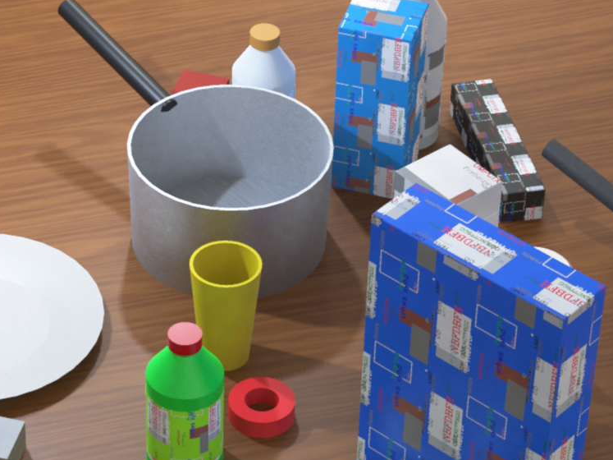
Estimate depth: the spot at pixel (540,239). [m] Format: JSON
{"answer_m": 2.65}
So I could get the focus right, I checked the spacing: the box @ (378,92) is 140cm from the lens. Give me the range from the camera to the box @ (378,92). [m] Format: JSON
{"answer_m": 1.4}
